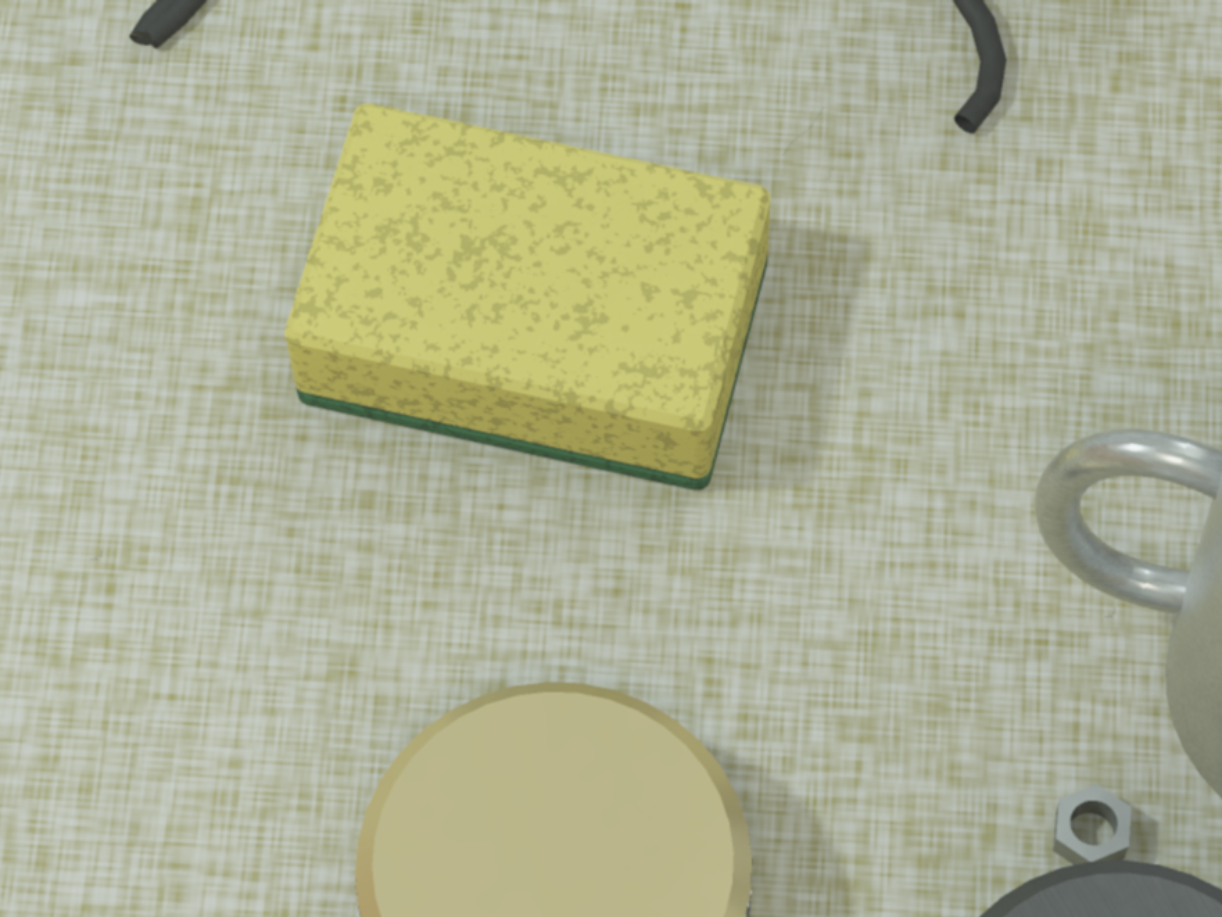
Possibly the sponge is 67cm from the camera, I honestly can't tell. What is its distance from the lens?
The sponge sits 86cm from the camera.

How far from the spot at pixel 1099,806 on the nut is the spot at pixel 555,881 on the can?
A straight line from the spot at pixel 555,881 on the can to the spot at pixel 1099,806 on the nut would be 12.7cm long.

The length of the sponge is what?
The true length of the sponge, not its pixel size, is 10.2cm.

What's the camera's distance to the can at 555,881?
The distance between the lens and the can at 555,881 is 80.2cm.

